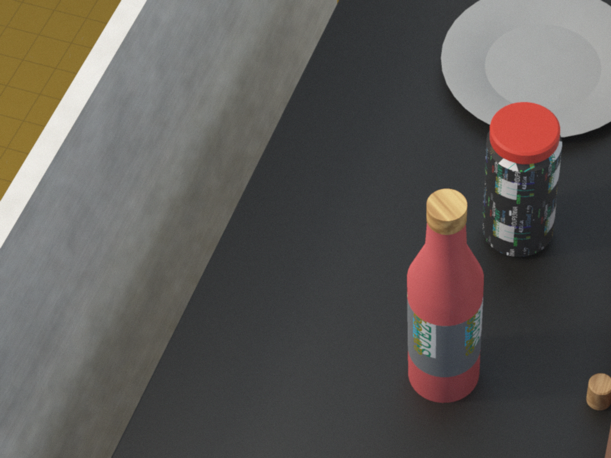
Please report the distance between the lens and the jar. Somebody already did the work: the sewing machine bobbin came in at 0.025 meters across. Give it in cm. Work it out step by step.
Real size ≈ 6.2 cm
Edges: (484, 177), (558, 180)
Apparent size = sqrt((558 - 484)^2 + (180 - 177)^2) = 74 px
Focal length ≈ 1730 px
Distance from the camera = focal length * real size / apparent size = 1730 * 6.2 / 74 = 144.9 cm
